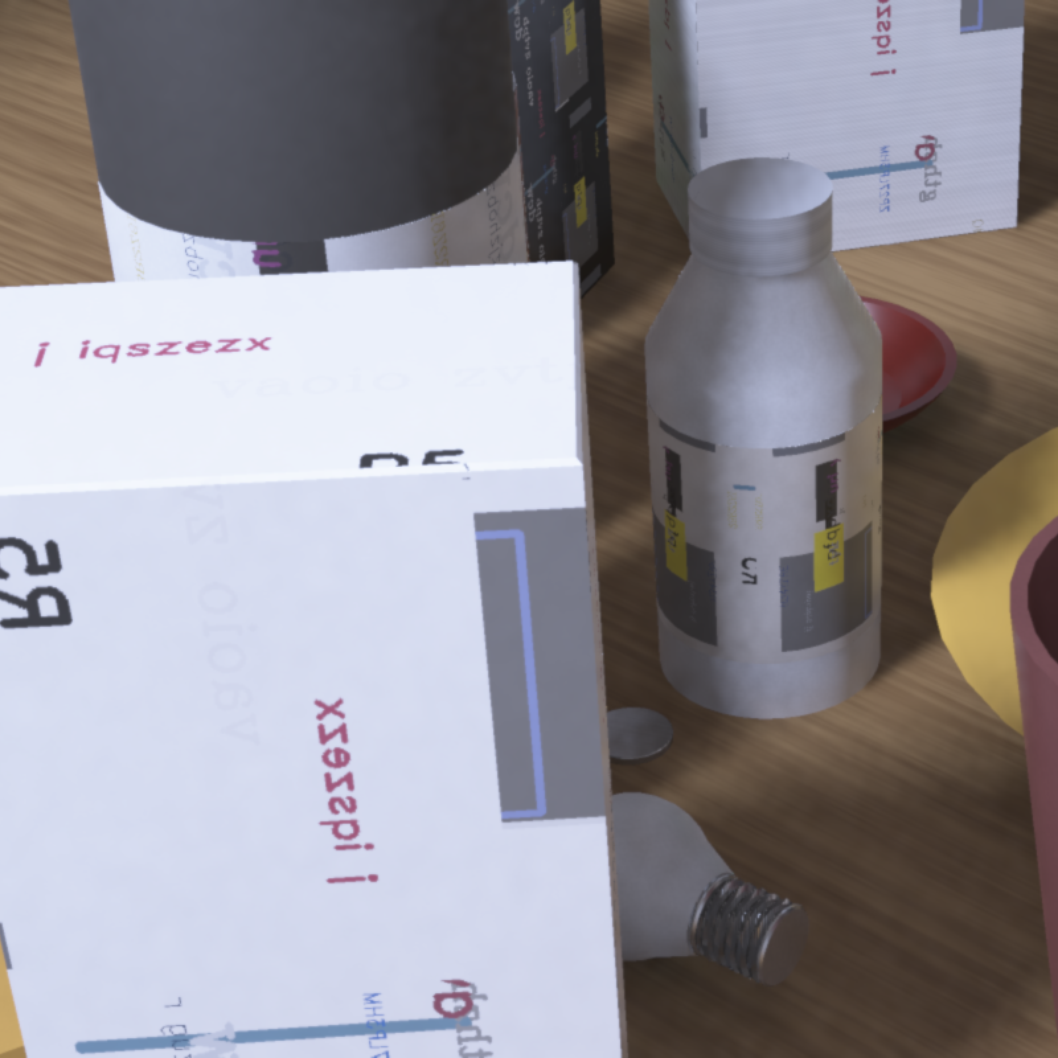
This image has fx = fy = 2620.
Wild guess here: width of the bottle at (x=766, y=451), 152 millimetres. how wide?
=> About 50 millimetres.
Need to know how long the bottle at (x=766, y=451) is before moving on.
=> About 124 millimetres.
